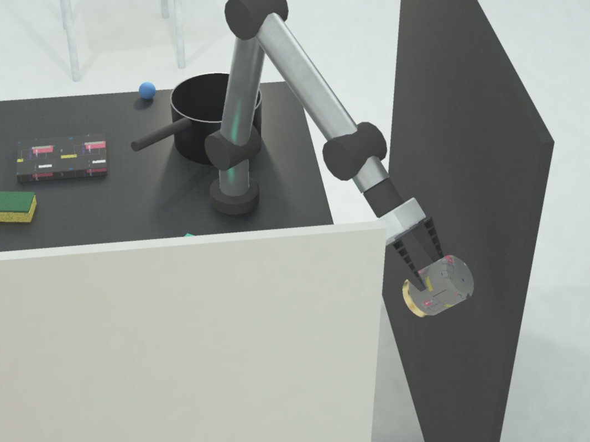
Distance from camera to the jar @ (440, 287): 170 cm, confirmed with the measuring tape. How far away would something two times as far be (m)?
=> Going by the figure you gave, it's 3.4 m.
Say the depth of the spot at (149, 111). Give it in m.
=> That's 2.3 m.
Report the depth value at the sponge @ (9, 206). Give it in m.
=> That's 2.01 m.
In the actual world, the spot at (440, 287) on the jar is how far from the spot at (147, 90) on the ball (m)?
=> Straight line: 0.88 m.
